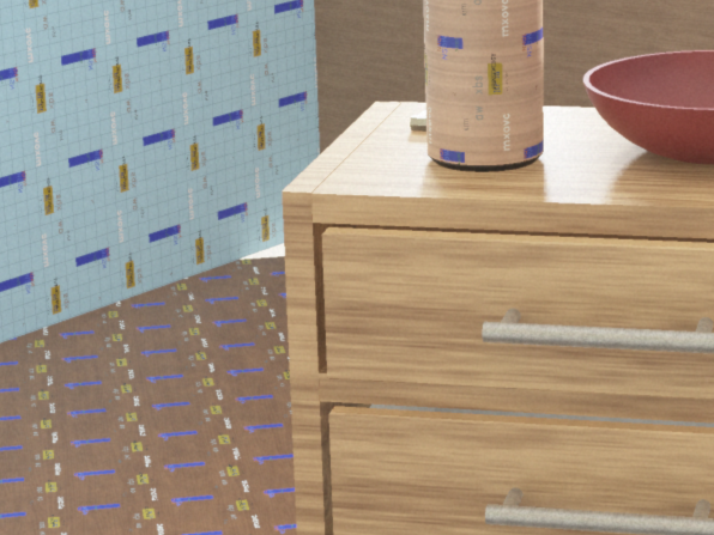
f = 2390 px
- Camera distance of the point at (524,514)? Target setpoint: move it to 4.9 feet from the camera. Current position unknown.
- About 4.2 feet
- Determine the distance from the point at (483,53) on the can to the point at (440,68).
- About 0.1 feet
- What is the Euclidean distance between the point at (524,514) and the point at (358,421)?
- About 0.4 feet
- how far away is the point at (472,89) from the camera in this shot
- About 4.3 feet
